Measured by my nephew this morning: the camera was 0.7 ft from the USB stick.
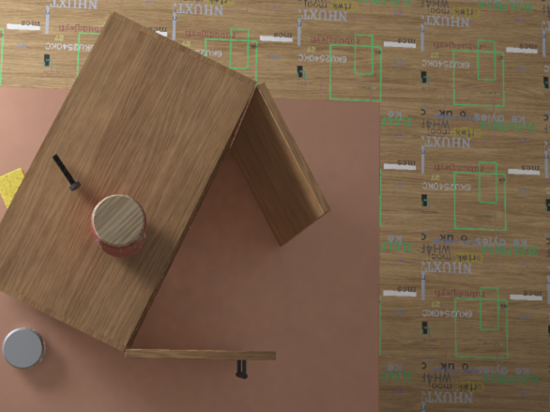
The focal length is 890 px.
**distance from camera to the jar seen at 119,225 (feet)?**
4.2 ft

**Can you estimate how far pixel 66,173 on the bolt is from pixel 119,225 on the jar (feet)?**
0.6 ft

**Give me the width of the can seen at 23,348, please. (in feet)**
0.3 ft

